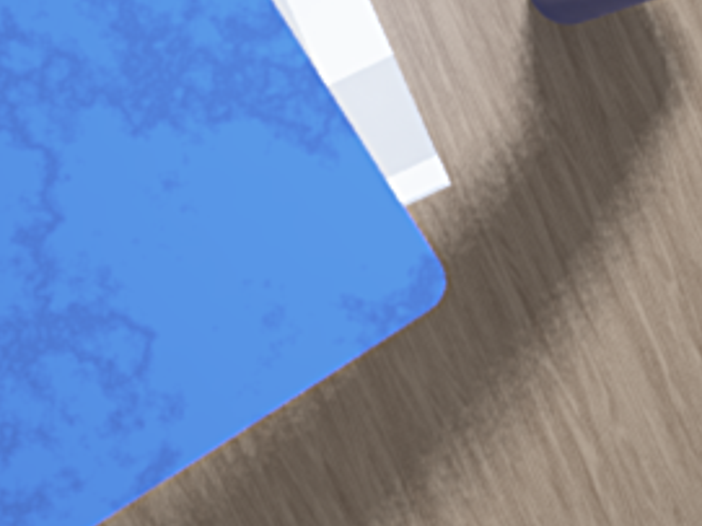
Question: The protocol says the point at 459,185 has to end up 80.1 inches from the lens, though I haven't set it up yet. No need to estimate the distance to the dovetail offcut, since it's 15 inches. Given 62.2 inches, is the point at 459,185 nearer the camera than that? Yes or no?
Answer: Yes

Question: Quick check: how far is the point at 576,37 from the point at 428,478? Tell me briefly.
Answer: Roughly 19.7 inches.

